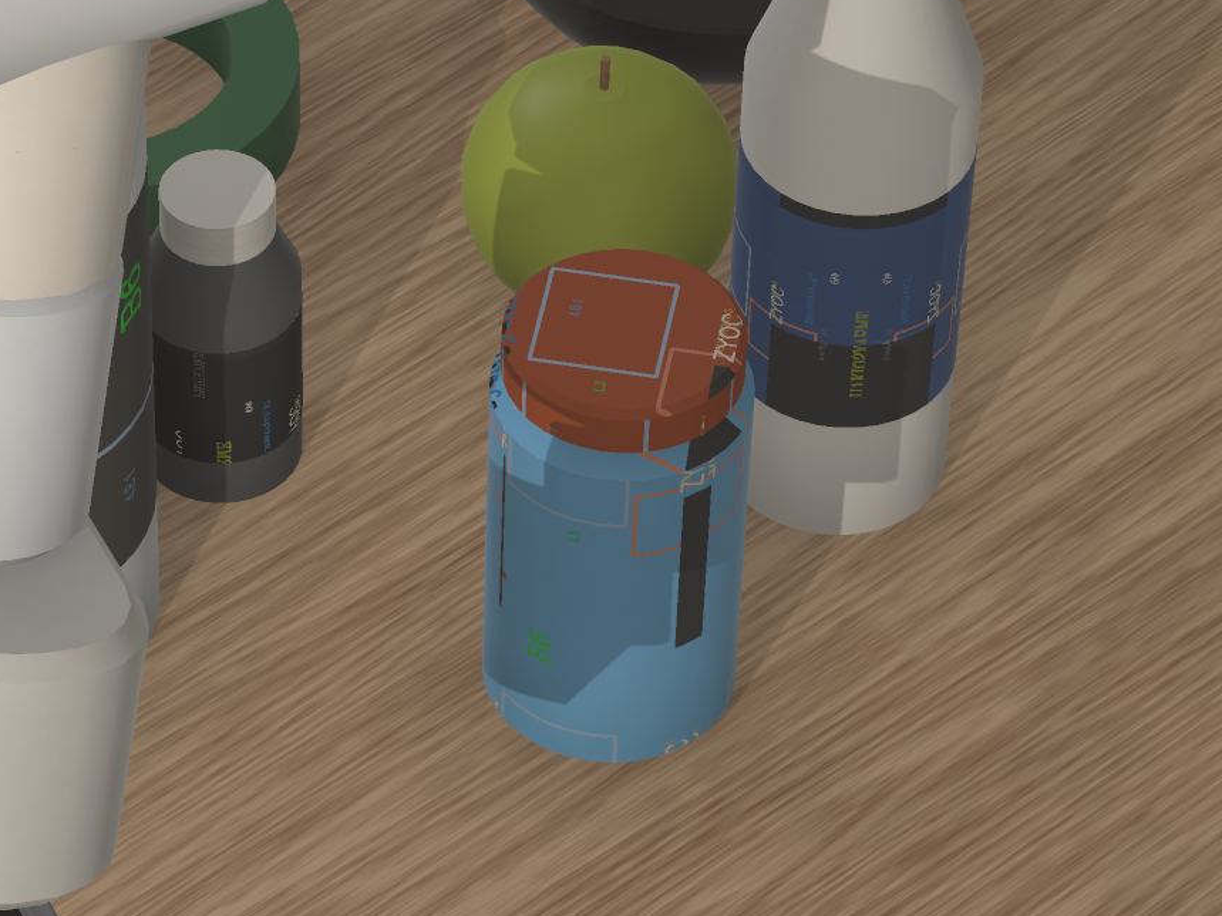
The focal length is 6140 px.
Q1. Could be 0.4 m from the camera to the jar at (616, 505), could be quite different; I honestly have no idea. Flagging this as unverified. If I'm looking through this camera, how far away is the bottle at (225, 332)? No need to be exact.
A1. About 1.6 m

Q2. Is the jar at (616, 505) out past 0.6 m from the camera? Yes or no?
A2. Yes

